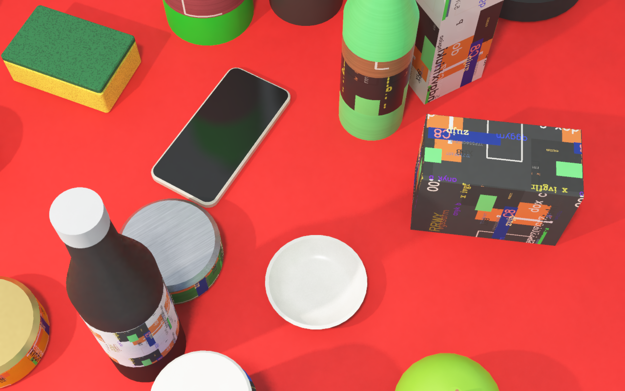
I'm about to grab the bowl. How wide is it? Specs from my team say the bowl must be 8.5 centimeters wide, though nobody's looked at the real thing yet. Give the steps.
Depth ≈ 67.0 cm
Opposite edges: (265, 282), (366, 282)
Size in pixels = 366 - 265 = 101 px
Focal length ≈ 820 px
True size = depth · size in pixels / focal length = 67.0 · 101 / 820 = 8.3 cm
